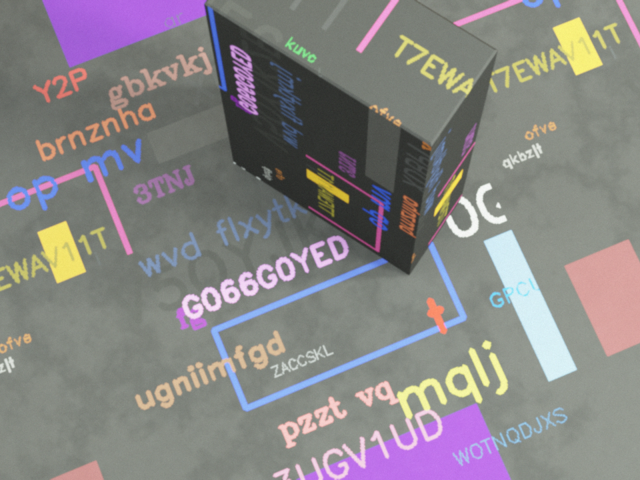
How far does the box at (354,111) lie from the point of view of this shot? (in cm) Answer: 55 cm.
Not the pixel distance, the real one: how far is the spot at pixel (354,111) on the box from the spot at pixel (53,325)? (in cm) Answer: Estimated: 20 cm.
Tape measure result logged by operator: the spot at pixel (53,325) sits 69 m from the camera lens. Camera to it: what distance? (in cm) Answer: Roughly 69 cm. The 69 m figure must have the wrong number or unit.
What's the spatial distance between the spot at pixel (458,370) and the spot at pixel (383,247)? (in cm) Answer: About 6 cm, straight-line.
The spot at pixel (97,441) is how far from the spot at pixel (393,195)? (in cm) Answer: Somewhere around 17 cm.
